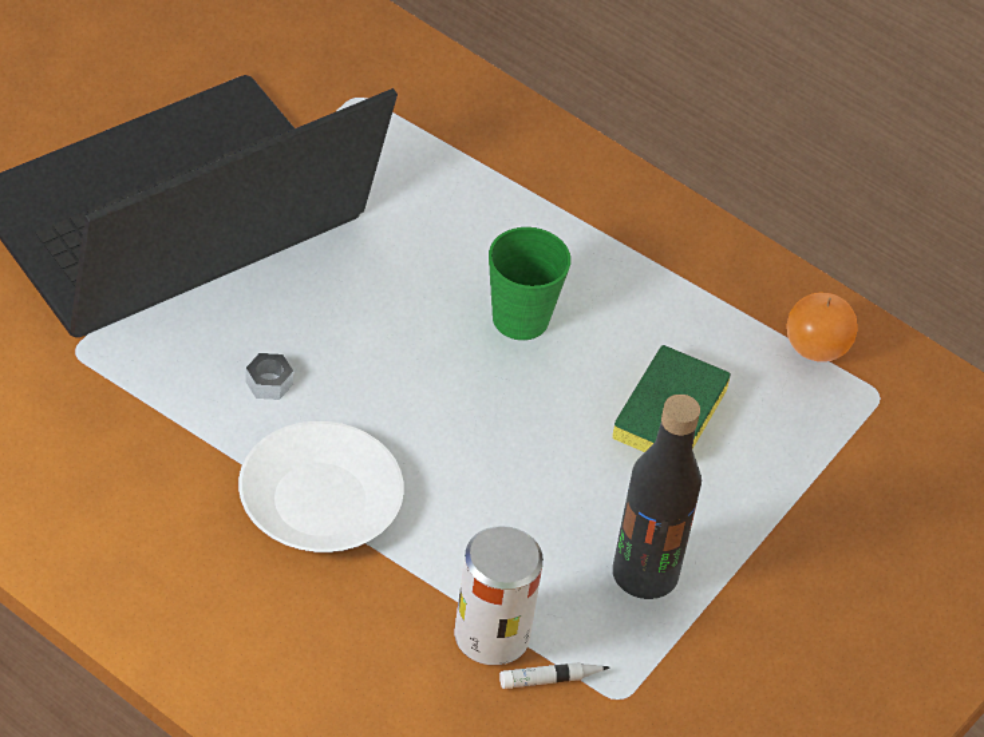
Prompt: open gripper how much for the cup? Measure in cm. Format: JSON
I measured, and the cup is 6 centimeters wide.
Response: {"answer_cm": 6}

